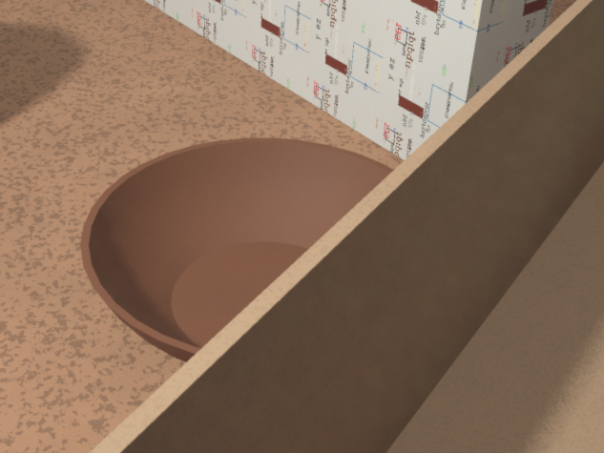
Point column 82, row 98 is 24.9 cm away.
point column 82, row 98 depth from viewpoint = 24.9 cm
